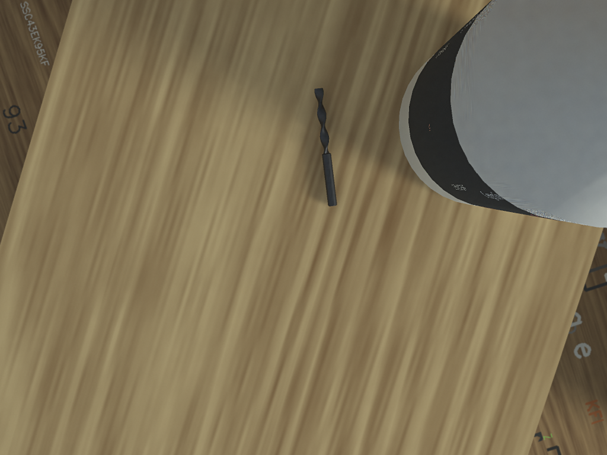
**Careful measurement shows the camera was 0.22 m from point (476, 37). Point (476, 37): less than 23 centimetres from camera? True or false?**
True

